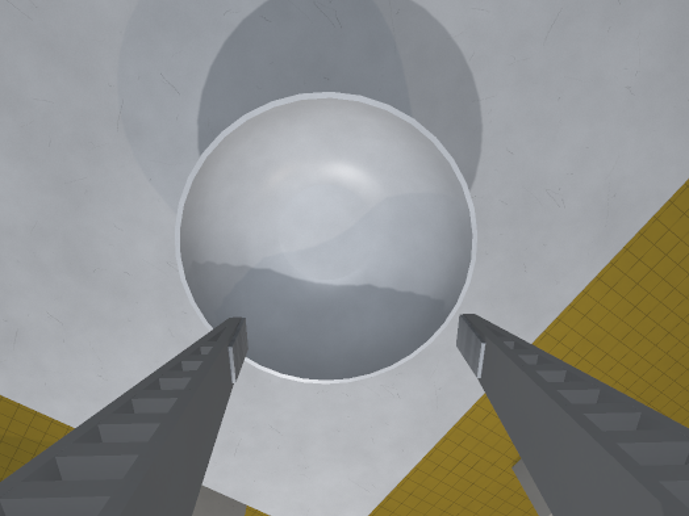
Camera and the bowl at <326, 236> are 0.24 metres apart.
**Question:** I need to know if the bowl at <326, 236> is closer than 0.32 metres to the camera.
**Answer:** Yes

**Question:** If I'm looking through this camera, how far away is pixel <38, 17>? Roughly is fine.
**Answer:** 0.2 metres

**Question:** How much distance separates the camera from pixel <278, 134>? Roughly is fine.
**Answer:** 0.2 metres

